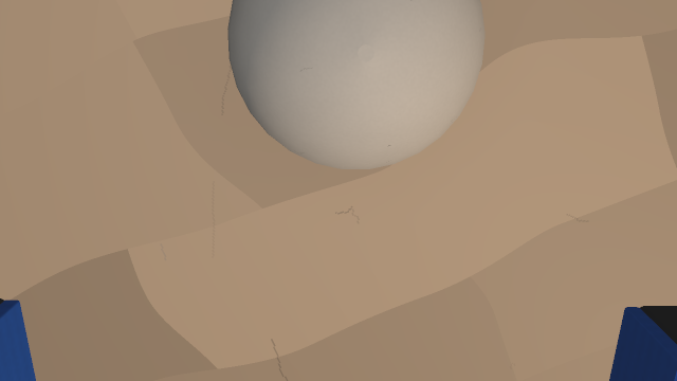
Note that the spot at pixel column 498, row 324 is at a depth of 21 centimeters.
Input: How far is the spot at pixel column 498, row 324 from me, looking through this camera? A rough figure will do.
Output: 21 centimeters
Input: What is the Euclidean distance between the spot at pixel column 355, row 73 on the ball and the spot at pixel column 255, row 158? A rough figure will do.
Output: 8 centimeters
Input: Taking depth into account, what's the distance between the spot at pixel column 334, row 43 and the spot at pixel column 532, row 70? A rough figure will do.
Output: 10 centimeters
